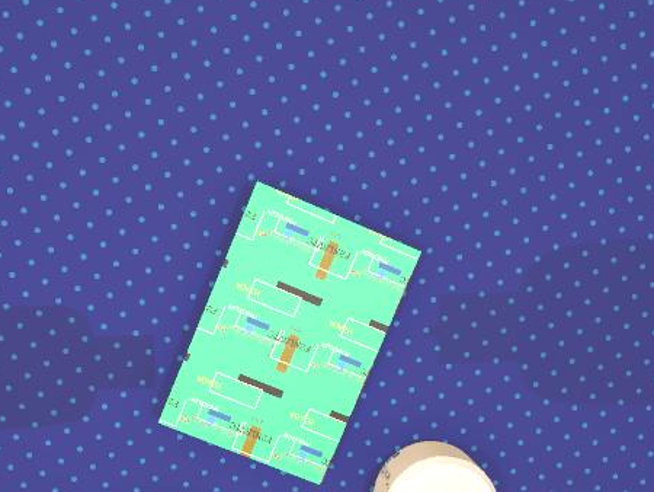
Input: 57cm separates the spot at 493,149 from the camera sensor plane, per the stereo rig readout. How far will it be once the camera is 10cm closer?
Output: 47cm
